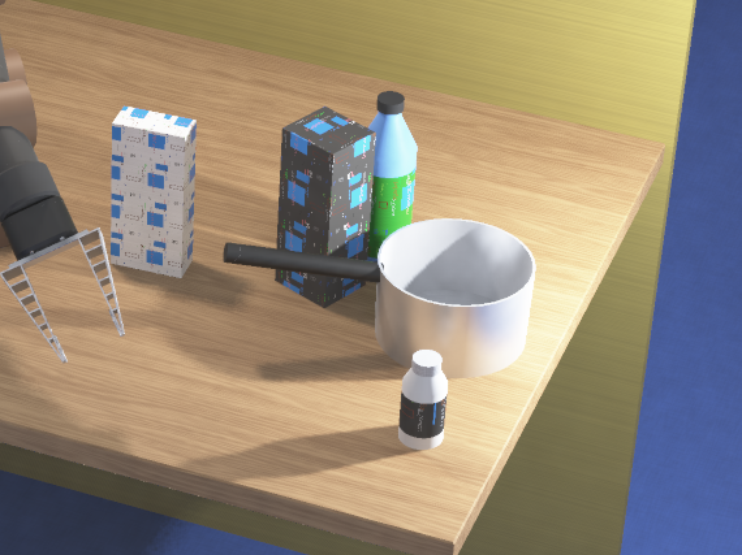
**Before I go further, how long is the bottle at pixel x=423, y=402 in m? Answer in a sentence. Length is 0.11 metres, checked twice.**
The longest visible dimension of the bottle at pixel x=423, y=402 is 0.11 metres.

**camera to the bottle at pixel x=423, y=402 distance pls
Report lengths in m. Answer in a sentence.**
In camera coordinates, the bottle at pixel x=423, y=402 has a depth of 3.02 metres.

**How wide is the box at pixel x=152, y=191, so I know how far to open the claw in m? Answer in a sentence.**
In reality, the box at pixel x=152, y=191 is 0.09 metres wide.

